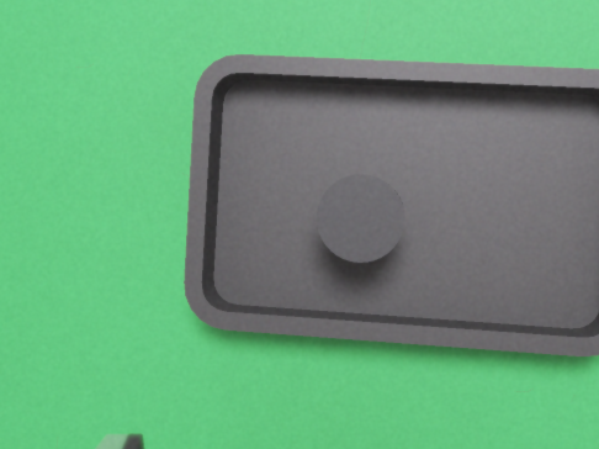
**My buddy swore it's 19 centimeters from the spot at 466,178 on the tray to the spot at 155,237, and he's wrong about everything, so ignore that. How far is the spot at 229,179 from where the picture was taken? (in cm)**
About 27.2 centimeters from the camera.

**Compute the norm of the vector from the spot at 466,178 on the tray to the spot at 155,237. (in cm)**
Roughly 11.3 centimeters in a straight line.

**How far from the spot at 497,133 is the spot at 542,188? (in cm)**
That's roughly 2.4 centimeters.

